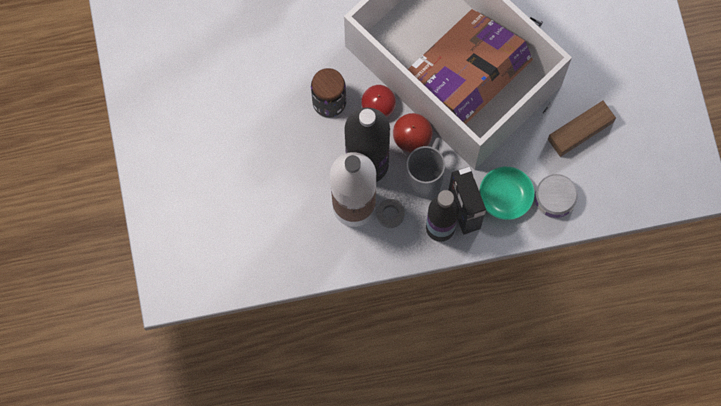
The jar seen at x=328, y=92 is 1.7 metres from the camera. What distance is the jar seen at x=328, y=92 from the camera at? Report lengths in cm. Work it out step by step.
Depth = 170.0 cm (your figure)
There's nothing to calculate: the depth is 170.0 cm.
